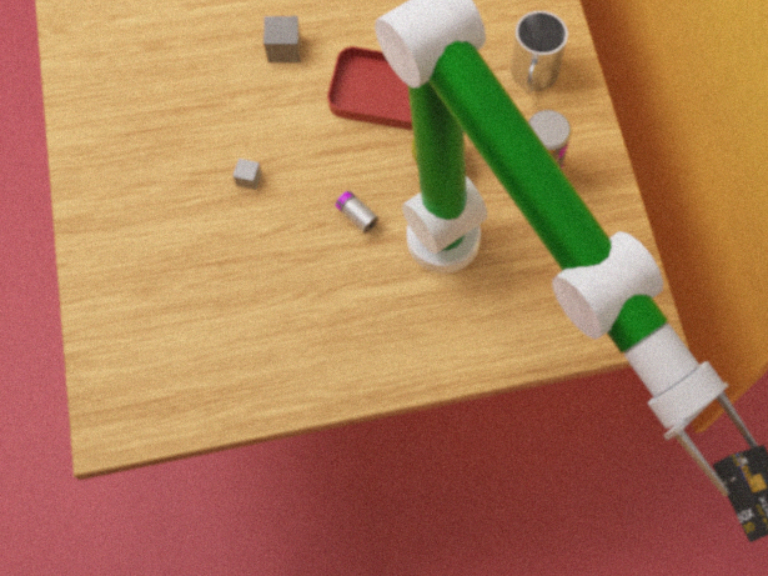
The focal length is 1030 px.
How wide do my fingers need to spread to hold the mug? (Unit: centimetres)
About 7.5cm

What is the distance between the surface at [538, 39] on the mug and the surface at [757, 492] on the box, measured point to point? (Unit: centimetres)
About 86.7cm

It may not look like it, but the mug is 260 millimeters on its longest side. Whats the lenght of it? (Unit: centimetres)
26cm

